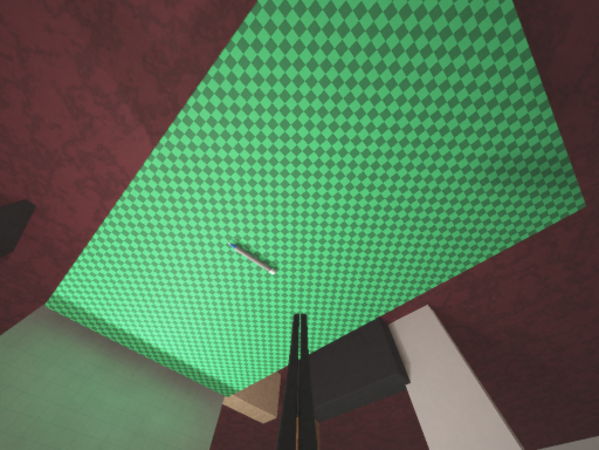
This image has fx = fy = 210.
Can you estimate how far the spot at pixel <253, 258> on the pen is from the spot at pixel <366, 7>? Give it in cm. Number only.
38.9

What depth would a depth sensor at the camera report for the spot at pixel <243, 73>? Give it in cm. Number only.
27.5

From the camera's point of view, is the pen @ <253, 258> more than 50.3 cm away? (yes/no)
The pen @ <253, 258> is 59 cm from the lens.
yes

